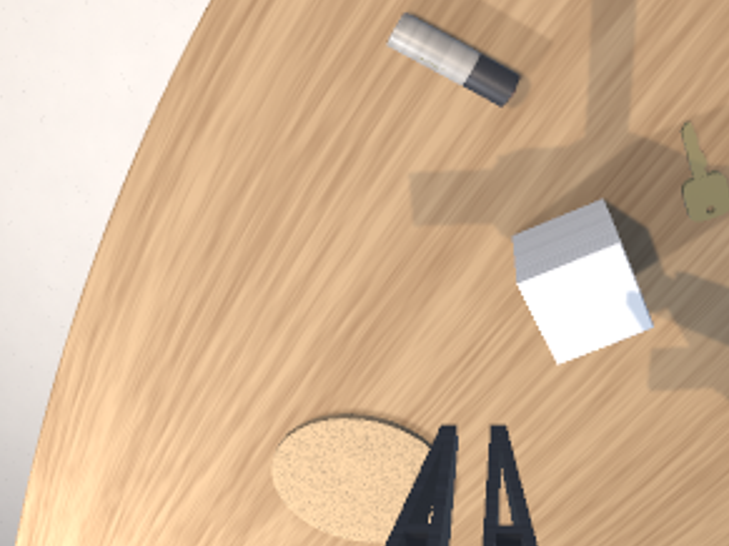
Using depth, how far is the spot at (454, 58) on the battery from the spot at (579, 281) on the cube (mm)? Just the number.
95
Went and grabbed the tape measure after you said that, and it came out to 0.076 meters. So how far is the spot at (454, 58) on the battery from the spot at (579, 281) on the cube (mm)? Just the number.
76
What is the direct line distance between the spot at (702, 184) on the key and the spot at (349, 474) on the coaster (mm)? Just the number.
189
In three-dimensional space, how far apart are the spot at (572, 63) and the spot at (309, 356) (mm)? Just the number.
146
